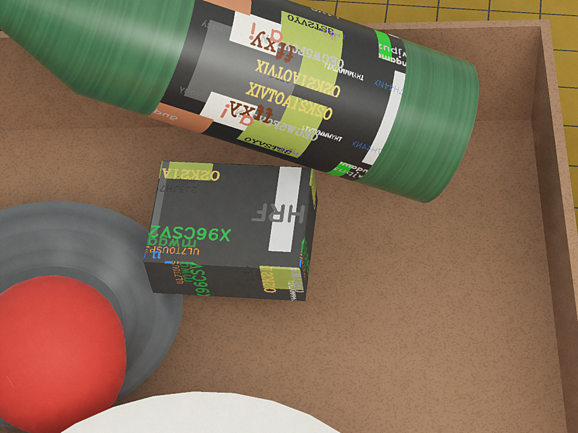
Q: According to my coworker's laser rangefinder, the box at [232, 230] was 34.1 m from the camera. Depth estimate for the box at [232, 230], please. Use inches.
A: That 34.1 m doesn't fit this picture. I'd estimate 34.1 inches.
